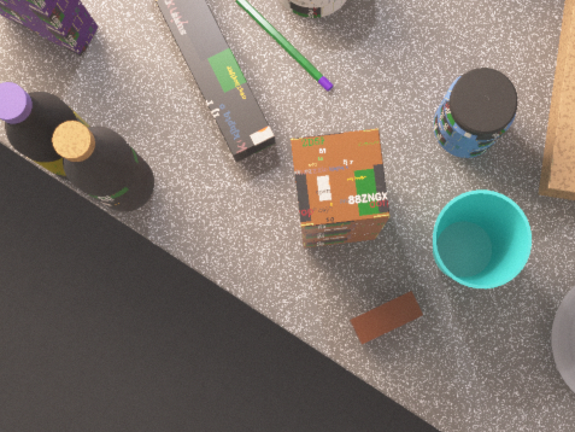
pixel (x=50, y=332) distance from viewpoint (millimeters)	1749
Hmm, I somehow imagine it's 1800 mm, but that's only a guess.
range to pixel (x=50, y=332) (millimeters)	1749
